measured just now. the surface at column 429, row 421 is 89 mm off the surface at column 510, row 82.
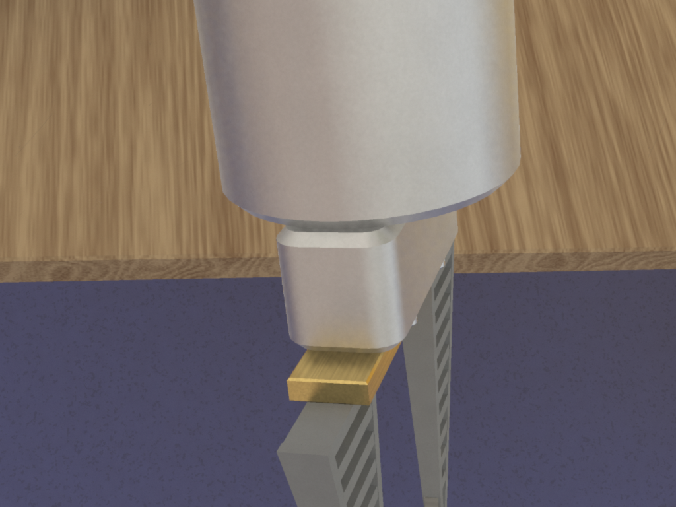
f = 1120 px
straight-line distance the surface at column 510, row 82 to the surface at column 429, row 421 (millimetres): 89
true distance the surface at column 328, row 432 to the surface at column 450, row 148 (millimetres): 47
